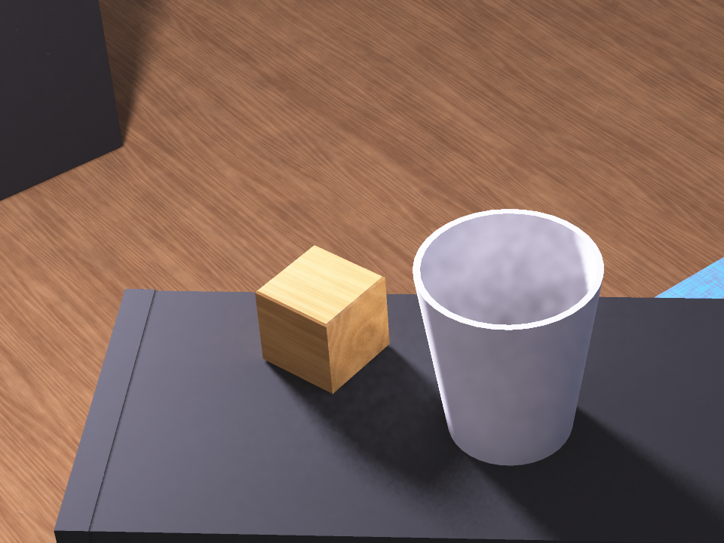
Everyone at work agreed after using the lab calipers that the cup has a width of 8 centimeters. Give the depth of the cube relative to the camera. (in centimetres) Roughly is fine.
96 centimeters
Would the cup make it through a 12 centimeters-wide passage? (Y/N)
Y
